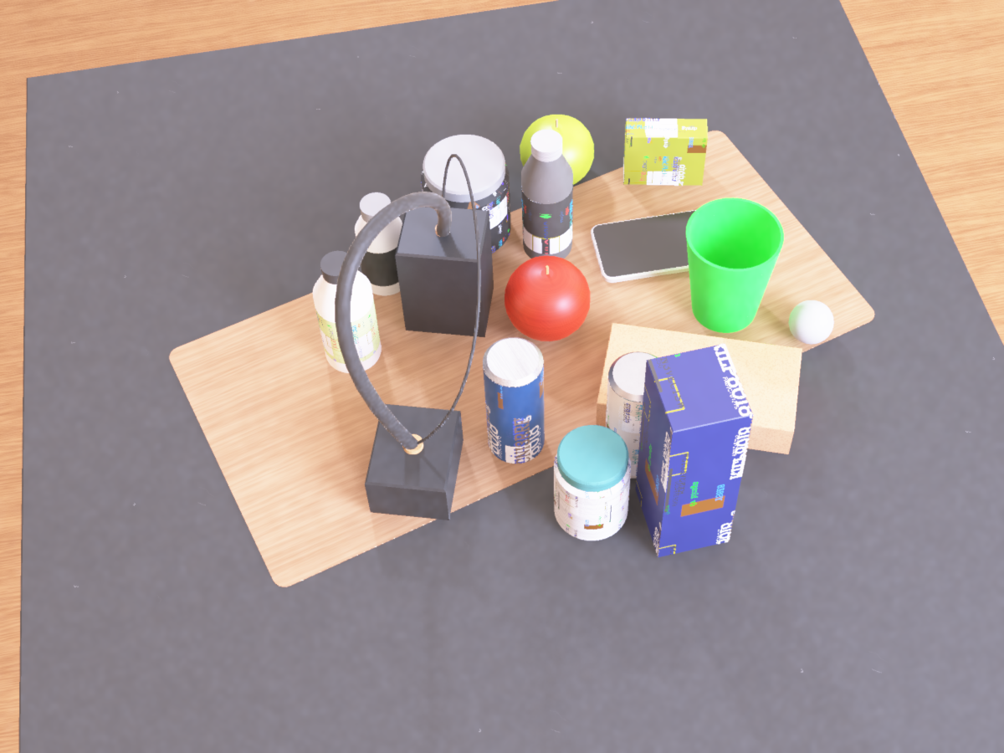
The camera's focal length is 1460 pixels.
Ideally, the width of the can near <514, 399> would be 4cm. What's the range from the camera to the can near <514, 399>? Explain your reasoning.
Actual span ≈ 5.1 cm
Endpoints: (485, 401), (543, 400)
Apparent span = √((543 − 485)² + (401 − 400)²) = 58 px
Distance = focal length × actual span ÷ apparent span = 1460 × 5.1 ÷ 58 = 128.4 cm
